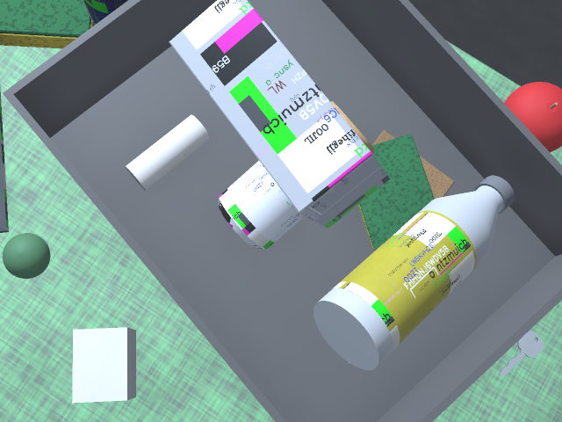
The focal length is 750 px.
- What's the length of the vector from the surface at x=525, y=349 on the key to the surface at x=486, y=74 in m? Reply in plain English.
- Around 0.27 m.
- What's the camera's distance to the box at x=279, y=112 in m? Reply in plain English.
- 0.51 m from the camera.
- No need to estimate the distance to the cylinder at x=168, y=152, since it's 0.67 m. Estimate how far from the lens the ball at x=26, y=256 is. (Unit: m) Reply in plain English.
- 0.64 m.
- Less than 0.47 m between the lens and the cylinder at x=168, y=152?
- No.
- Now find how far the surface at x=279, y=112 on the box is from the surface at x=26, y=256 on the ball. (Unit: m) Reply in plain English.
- 0.27 m
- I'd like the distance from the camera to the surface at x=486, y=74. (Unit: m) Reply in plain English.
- 0.74 m from the camera.
